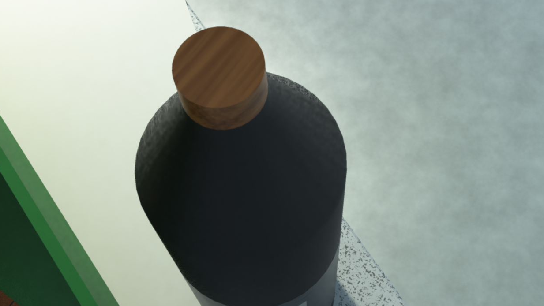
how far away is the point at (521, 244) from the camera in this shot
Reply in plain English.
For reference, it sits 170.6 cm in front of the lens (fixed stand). Seen from the camera, the point at (521, 244) lies at a depth of 170.6 cm.
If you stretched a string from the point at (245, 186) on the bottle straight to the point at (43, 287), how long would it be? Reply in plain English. As the crow flies, the point at (245, 186) on the bottle to the point at (43, 287) is 37.8 cm.
